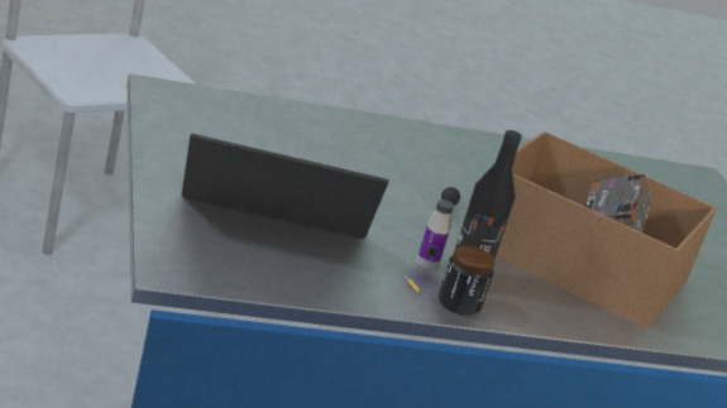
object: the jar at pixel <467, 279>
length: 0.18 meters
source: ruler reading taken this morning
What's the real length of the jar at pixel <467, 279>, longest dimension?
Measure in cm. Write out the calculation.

Physical size = 18.0 cm, as given
There's nothing to calculate: the length is 18.0 cm.
